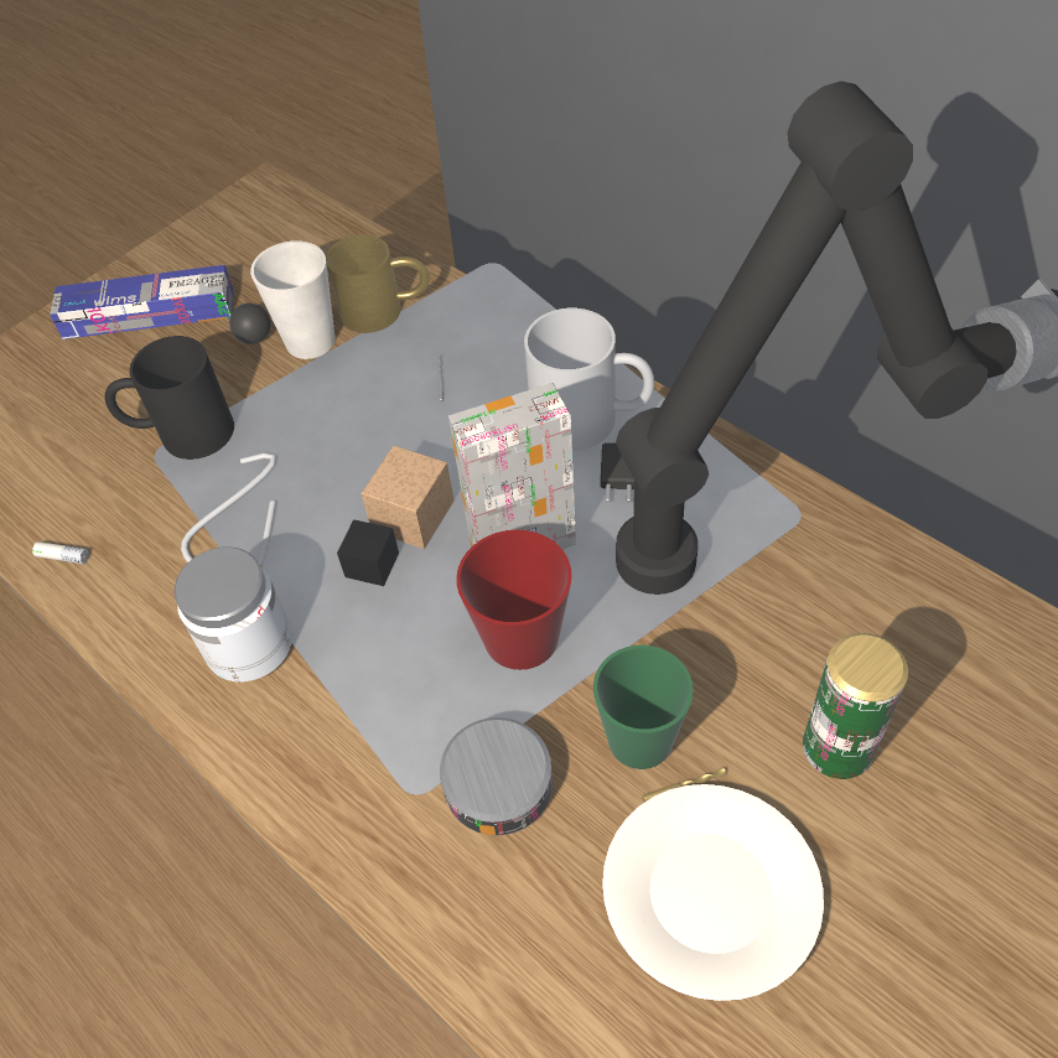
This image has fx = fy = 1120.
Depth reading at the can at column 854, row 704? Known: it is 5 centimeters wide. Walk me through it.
Physical size ≈ 5.0 cm, as given
Edges: (816, 694), (889, 718)
Size in the image = sqrt((889 - 816)^2 + (718 - 694)^2) = 77 px
Depth = focal length * physical size / size in the image = 1120 * 5.0 / 77 = 72.7 cm
